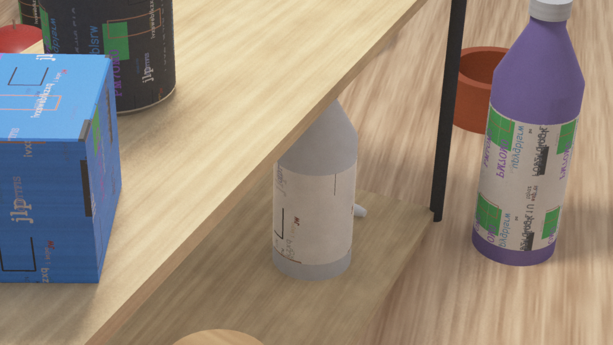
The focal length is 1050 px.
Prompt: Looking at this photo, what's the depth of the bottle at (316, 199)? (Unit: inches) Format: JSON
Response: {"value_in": 29.4}

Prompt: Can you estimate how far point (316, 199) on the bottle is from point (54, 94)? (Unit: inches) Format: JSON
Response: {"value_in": 14.1}

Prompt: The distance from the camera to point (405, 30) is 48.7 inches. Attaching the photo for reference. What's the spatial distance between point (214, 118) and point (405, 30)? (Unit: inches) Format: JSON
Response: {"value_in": 28.4}

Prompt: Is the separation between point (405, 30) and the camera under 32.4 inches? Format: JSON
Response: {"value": false}

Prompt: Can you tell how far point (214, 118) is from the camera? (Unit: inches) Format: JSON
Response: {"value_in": 21.6}

